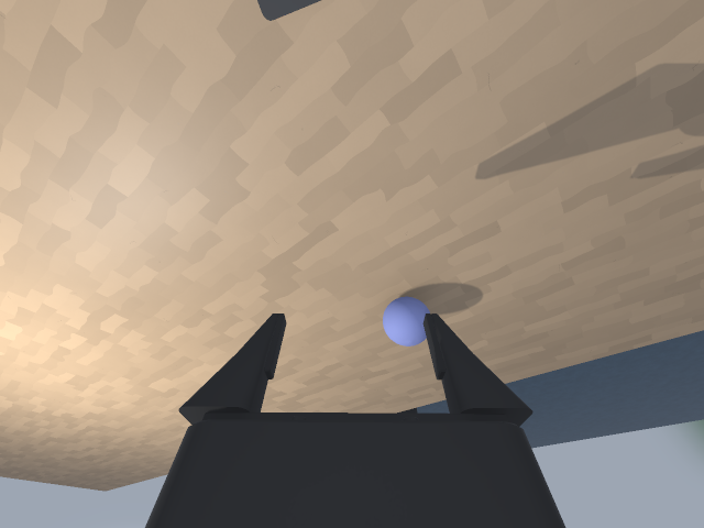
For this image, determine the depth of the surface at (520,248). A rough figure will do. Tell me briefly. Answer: Around 20 cm.
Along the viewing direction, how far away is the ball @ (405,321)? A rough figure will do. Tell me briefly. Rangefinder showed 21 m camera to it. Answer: I think there's been a mix-up: it looks like 21 cm, not 21 m.
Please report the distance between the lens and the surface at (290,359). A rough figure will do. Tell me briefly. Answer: Somewhere near 31 cm.
